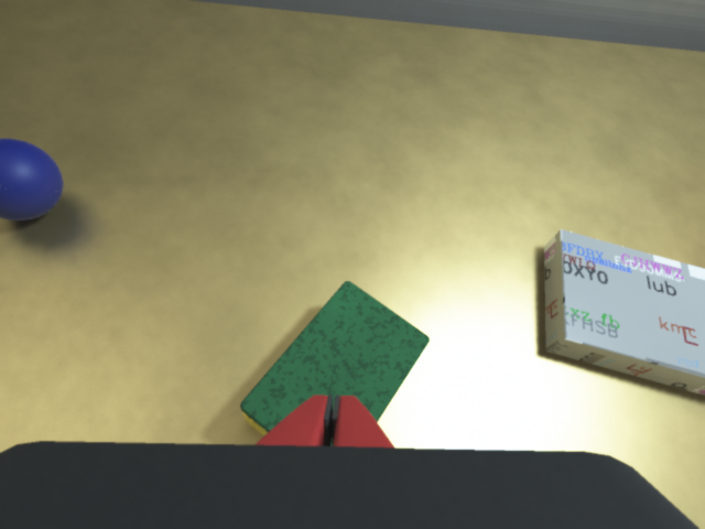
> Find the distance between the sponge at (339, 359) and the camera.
~25.8 cm
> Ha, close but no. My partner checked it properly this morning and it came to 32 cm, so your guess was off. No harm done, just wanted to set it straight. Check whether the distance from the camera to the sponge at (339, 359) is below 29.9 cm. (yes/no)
No
